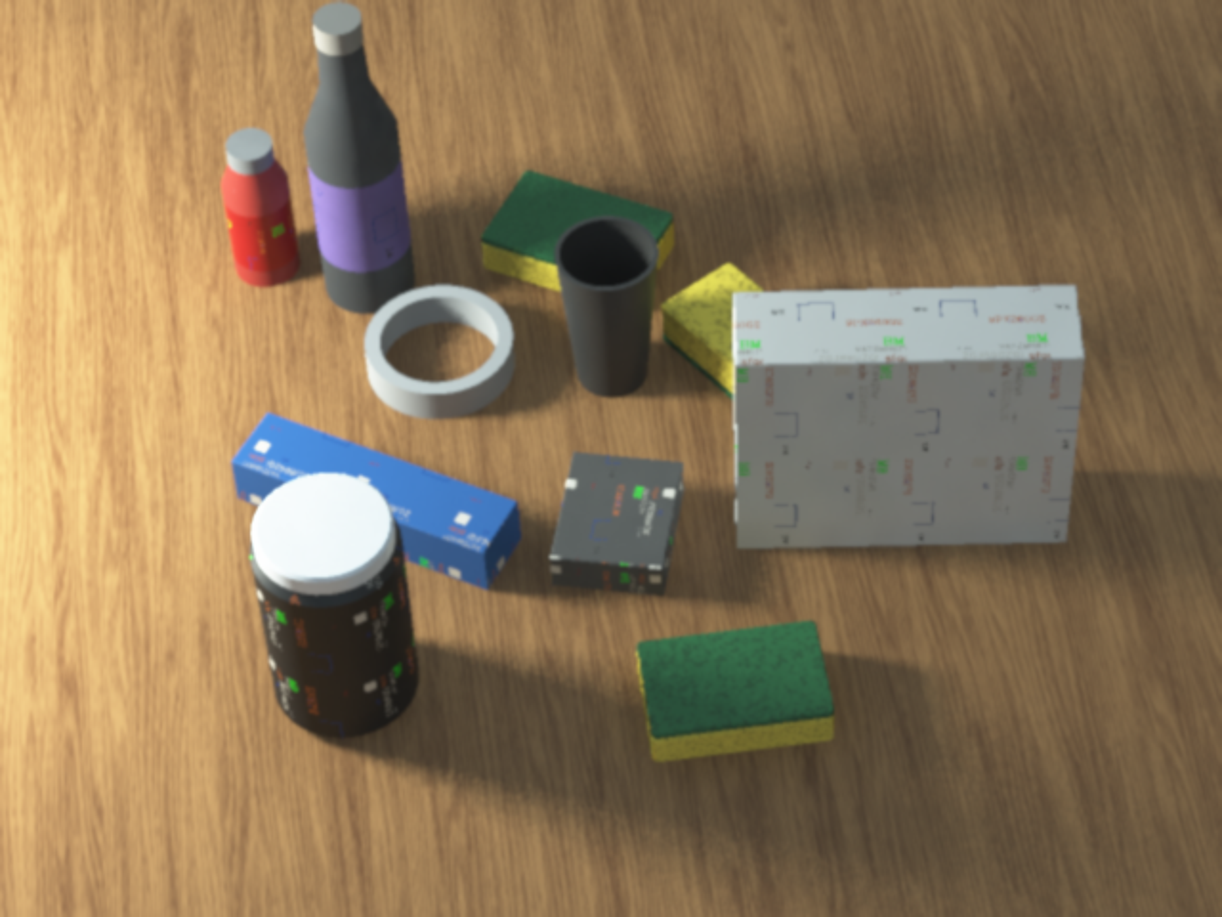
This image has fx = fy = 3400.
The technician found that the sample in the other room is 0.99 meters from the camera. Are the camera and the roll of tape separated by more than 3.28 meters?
nope
